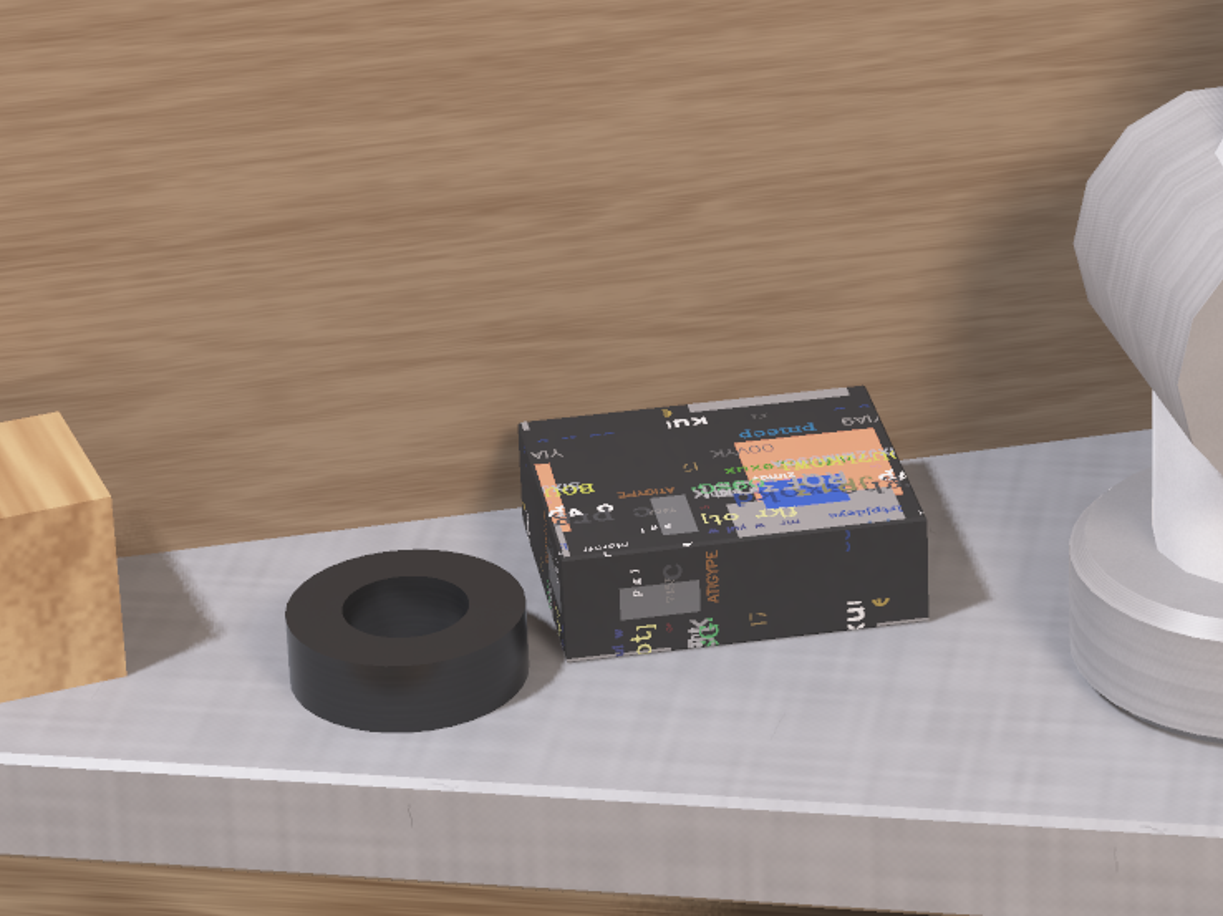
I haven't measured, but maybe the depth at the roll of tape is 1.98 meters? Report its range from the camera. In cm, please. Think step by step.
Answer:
True span ≈ 6.0 cm
Edge pixels: (286, 647), (526, 635)
Apparent span = √((526 - 286)² + (647 - 635)²) = 240 px
Focal length ≈ 5240 px
Distance = focal length × true span / apparent span = 5240 × 6.0 / 240 = 131.0 cm
